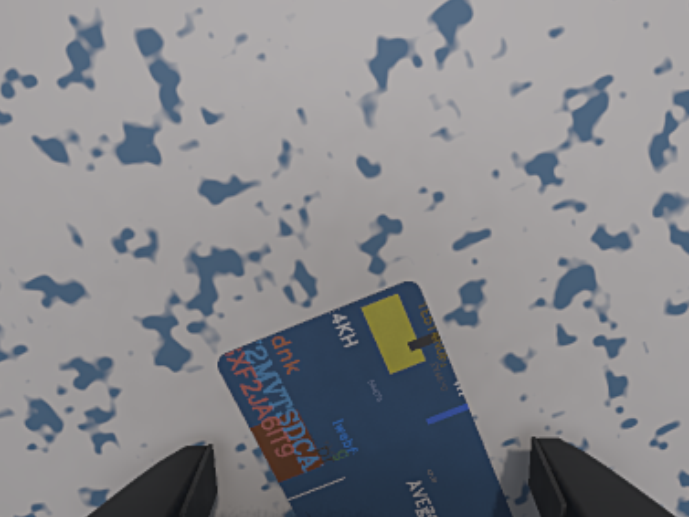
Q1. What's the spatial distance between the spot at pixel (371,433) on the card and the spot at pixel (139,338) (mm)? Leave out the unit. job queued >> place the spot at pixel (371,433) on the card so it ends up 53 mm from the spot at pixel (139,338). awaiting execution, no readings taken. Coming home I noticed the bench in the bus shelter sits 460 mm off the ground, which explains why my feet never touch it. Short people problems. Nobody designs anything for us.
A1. 63

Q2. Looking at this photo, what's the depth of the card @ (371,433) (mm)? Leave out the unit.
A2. 163

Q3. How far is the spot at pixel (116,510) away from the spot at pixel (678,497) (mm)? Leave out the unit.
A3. 147

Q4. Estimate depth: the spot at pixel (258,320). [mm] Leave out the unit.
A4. 154

